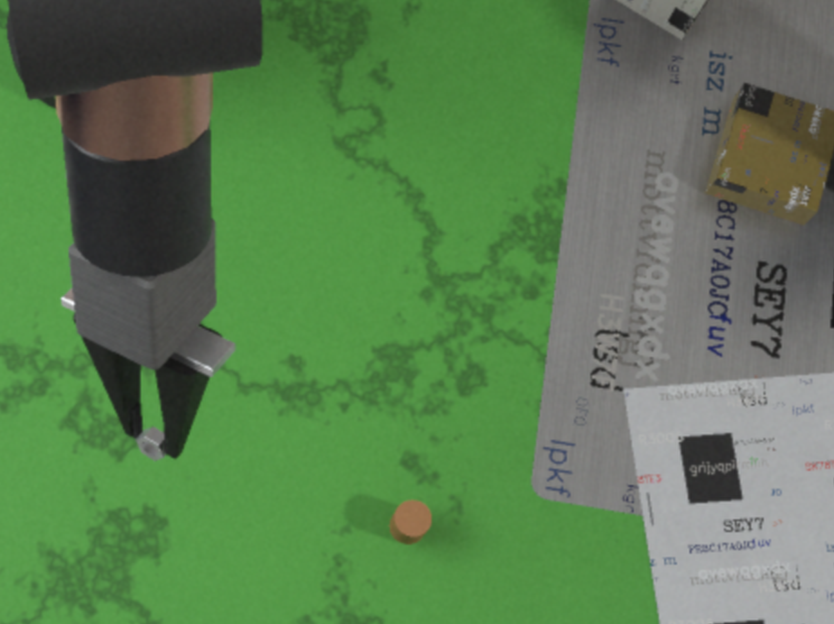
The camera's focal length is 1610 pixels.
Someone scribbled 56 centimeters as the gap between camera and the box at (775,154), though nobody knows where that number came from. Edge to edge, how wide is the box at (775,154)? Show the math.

Depth: about 112.5 cm
Edges: (723, 138), (826, 169)
Span in pixels = sqrt((826 - 723)^2 + (169 - 138)^2) = 108 px
Real span = depth * span in pixels / focal length = 112.5 * 108 / 1610 = 7.5 cm
